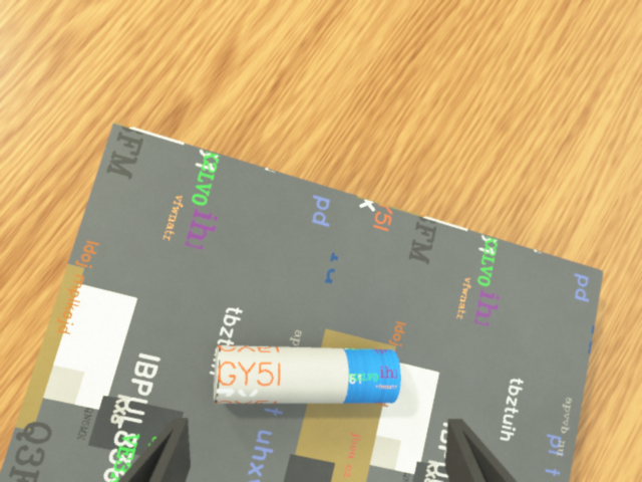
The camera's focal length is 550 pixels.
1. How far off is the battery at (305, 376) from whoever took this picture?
0.203 metres.
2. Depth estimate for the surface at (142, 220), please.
0.216 metres.
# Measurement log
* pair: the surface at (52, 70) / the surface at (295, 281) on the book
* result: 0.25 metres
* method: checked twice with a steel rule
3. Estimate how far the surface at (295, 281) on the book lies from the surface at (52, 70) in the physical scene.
0.25 metres.
